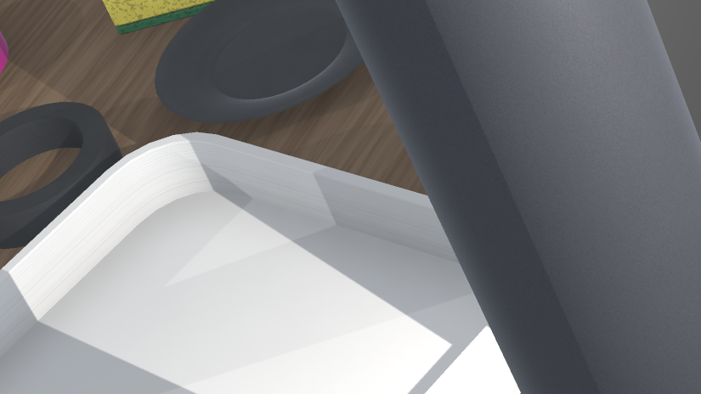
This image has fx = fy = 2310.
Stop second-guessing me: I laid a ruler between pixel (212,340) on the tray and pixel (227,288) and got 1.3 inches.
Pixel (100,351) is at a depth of 40.2 inches.
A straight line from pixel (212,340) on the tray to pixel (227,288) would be 1.3 inches long.
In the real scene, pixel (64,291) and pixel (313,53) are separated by 7.1 inches, point to point.
